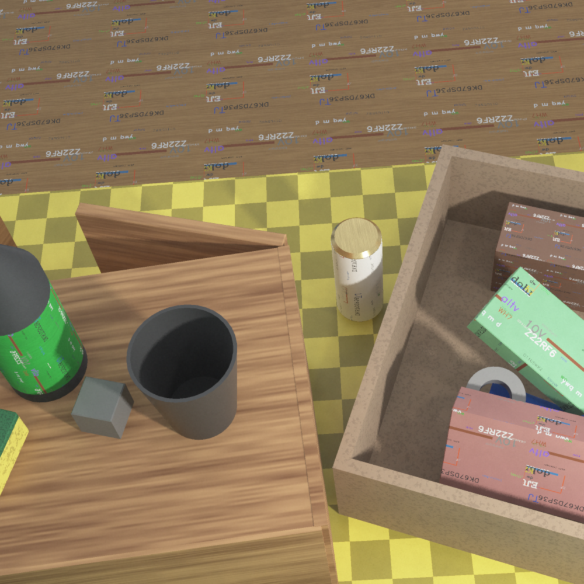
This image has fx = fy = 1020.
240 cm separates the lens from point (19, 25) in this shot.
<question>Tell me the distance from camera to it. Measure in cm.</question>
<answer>240 cm</answer>
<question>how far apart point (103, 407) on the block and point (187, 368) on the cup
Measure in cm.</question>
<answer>7.5 cm</answer>
